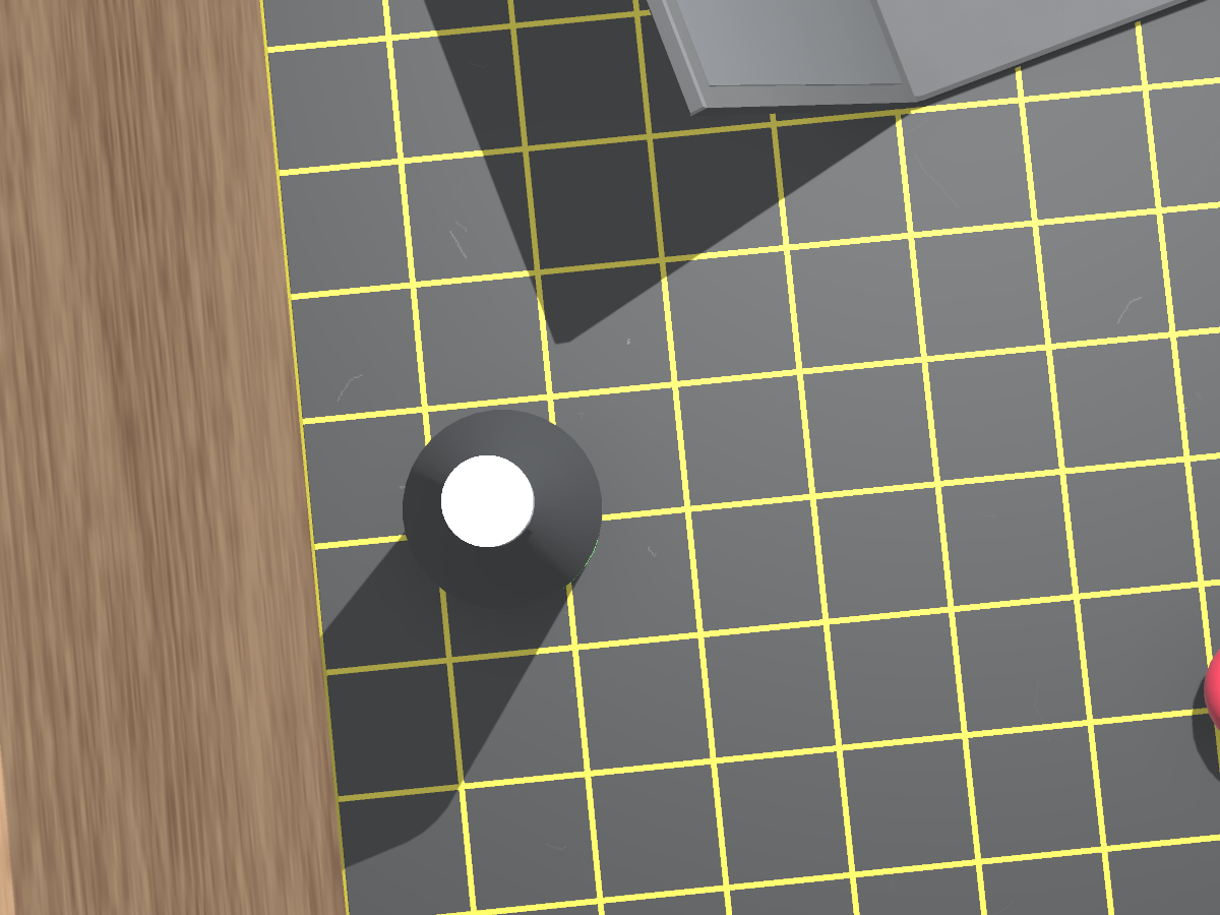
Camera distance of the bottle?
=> 710 mm
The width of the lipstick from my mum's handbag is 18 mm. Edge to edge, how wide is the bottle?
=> 75 mm
